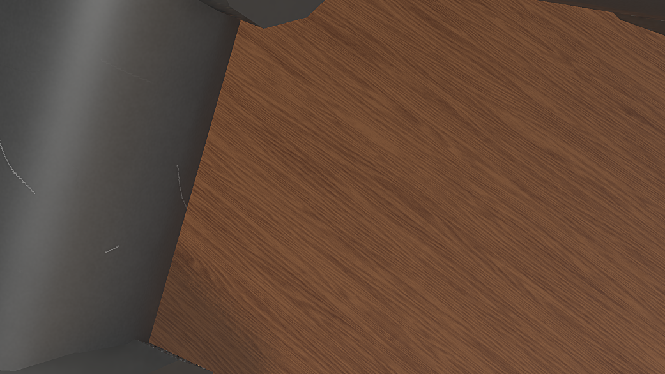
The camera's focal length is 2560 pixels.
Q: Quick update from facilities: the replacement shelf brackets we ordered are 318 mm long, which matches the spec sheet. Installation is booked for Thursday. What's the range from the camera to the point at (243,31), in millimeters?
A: 2481 mm
